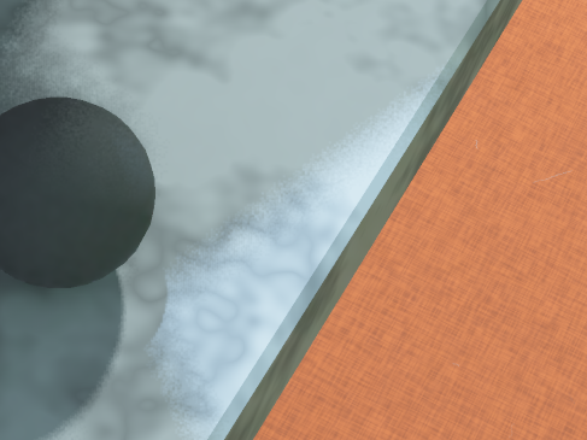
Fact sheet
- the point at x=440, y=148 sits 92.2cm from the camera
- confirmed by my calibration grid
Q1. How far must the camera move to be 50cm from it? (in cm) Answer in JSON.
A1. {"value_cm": 42.2}

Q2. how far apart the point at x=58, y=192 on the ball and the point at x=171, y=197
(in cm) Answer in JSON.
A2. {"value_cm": 3.3}

